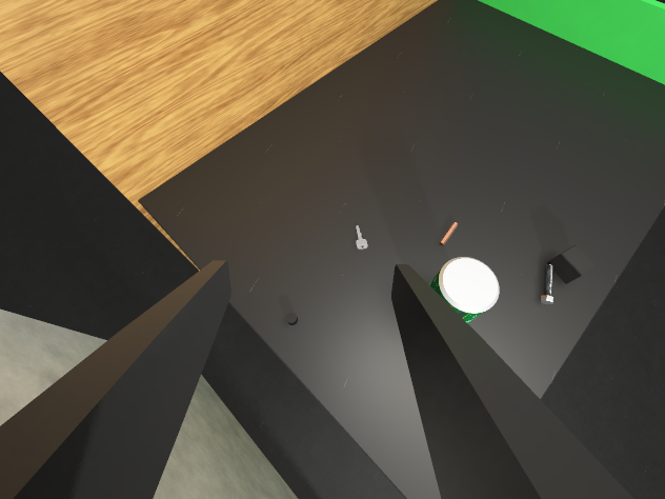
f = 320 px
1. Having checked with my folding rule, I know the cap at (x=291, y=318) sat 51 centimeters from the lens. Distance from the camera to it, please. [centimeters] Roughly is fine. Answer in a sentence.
The distance between the lens and the cap at (x=291, y=318) is 51 centimeters.
